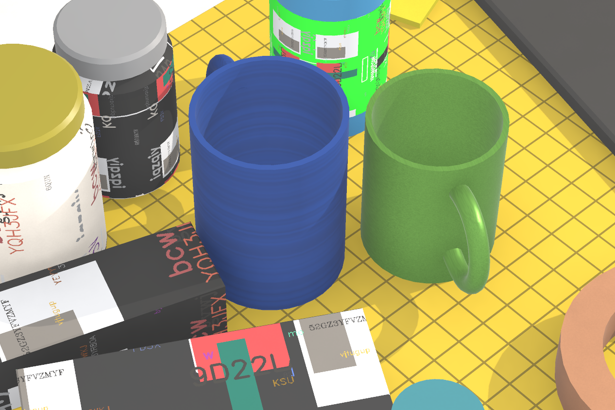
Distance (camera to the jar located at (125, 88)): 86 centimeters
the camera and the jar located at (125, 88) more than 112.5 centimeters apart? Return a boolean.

False

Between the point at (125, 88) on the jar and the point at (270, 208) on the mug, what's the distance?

10.1 centimeters.

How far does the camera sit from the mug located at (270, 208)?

81.8 centimeters.

